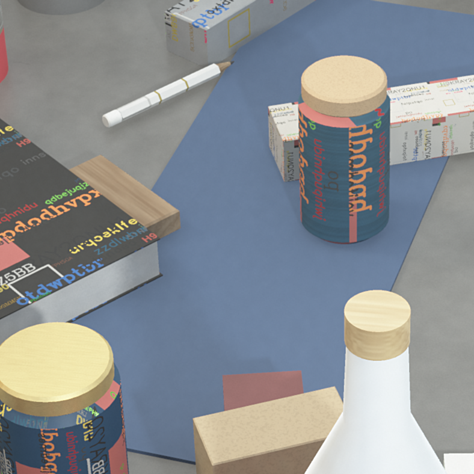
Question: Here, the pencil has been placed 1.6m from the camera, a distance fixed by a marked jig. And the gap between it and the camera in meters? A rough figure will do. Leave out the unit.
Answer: 1.6

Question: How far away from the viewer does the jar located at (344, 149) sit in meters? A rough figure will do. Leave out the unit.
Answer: 1.4

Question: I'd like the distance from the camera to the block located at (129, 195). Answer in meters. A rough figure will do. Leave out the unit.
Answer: 1.5

